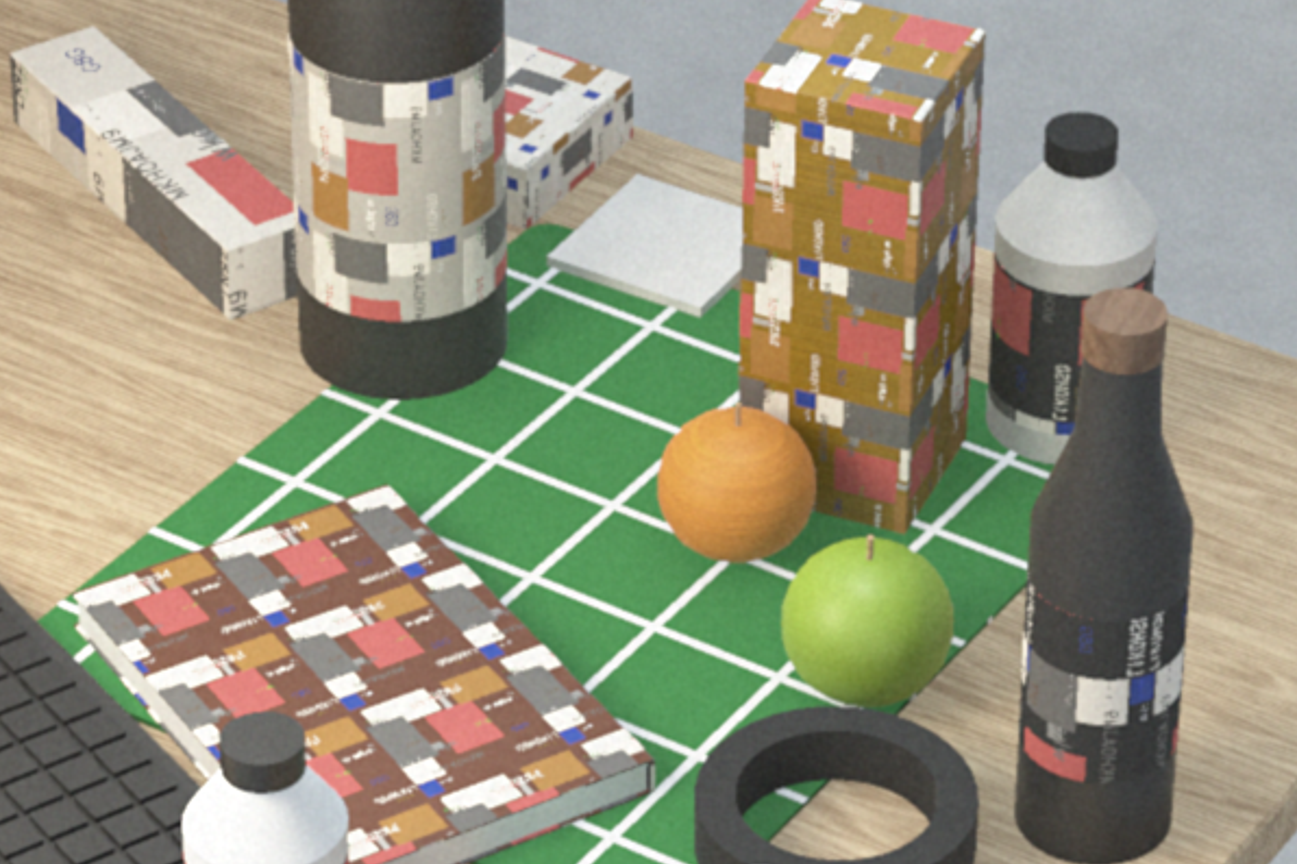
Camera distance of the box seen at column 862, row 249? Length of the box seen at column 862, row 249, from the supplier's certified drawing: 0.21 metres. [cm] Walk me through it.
Physical size = 21.0 cm (given)
Edges: (844, 516), (867, 5)
Apparent size = √((867 - 844)² + (516 - 5)²) = 512 px
Focal length ≈ 5560 px
Depth = focal length × physical size / apparent size = 5560 × 21.0 / 512 = 228.0 cm
